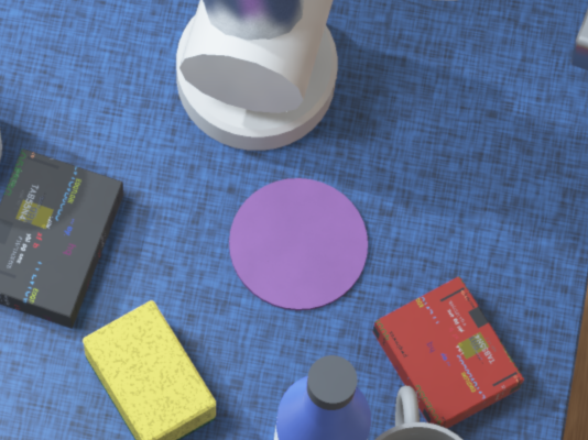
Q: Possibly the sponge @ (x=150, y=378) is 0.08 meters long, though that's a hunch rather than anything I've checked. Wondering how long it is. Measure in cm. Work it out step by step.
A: Distance from the camera ≈ 168.7 cm
Edges: (115, 320), (184, 435)
Size in the image = √((184 − 115)² + (435 − 320)²) = 134 px
Focal length ≈ 2450 px
Real size = distance from the camera × size in the image / focal length = 168.7 × 134 / 2450 = 9.2 cm
